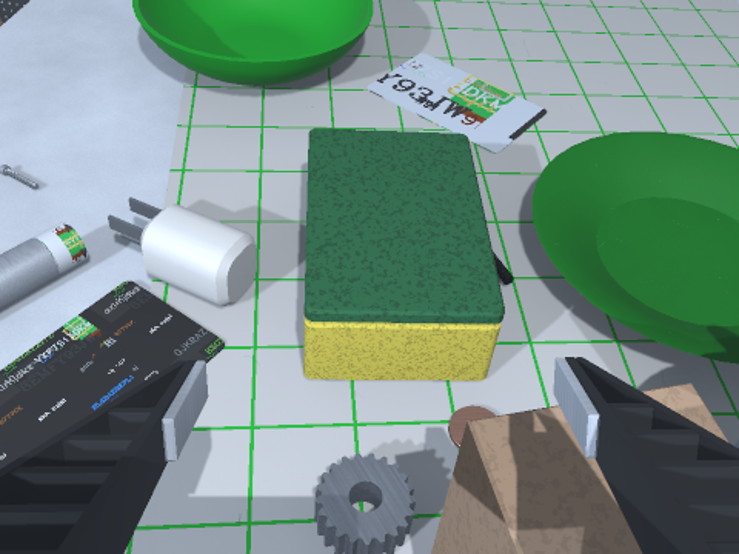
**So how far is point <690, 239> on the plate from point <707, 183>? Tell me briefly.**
I'd say 3.9 cm.

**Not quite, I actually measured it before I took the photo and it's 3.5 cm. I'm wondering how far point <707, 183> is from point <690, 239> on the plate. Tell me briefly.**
Based on your figure, 3.5 cm.

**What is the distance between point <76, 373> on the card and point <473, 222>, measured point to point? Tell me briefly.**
Straight line: 14.1 cm.

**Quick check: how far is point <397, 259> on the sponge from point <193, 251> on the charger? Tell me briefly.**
I get 7 cm.

